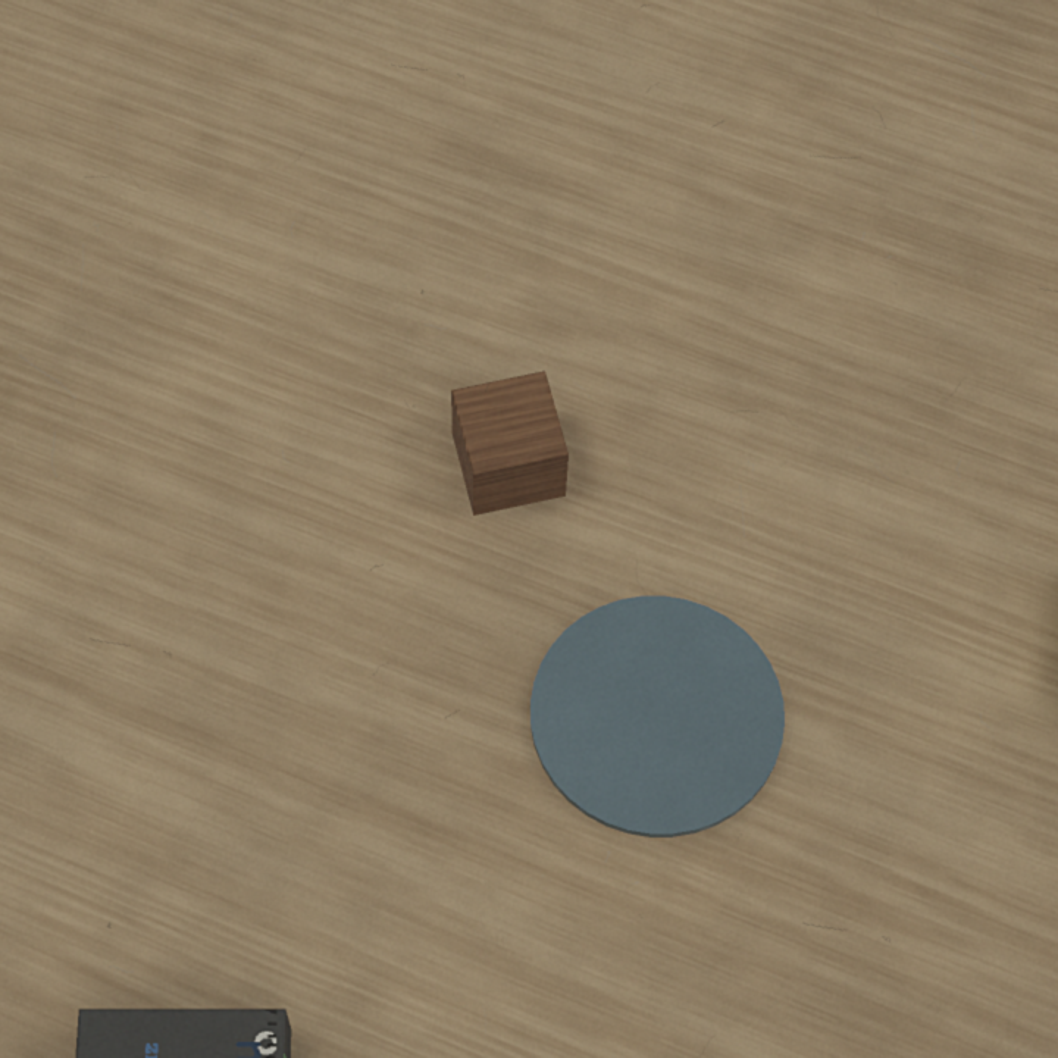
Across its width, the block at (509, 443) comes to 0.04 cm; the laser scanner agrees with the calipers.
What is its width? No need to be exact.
I think there's been a mix-up: it looks like 0.04 metres, not 0.04 cm.
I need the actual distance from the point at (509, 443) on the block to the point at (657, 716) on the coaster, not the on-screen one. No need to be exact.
Approx. 0.11 metres.
